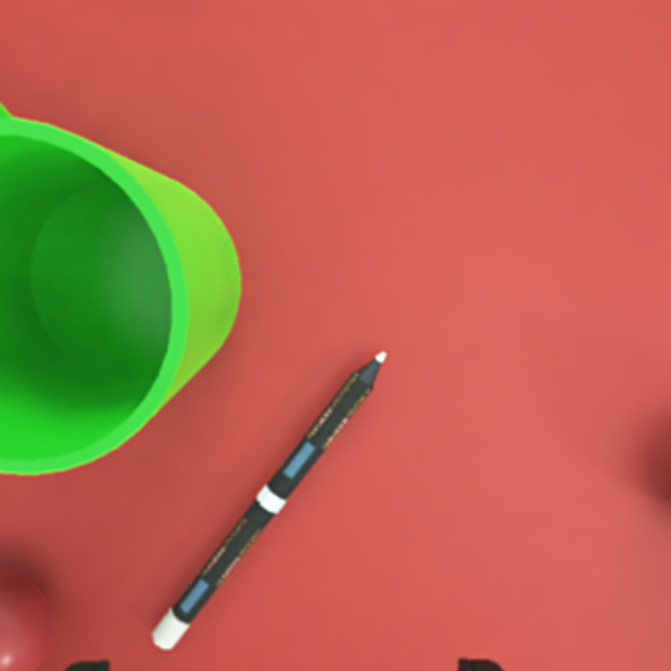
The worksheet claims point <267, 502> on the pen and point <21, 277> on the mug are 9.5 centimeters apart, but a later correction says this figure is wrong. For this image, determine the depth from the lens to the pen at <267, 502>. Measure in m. 0.221 m
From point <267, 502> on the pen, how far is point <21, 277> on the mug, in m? 0.109 m
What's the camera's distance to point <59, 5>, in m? 0.207 m
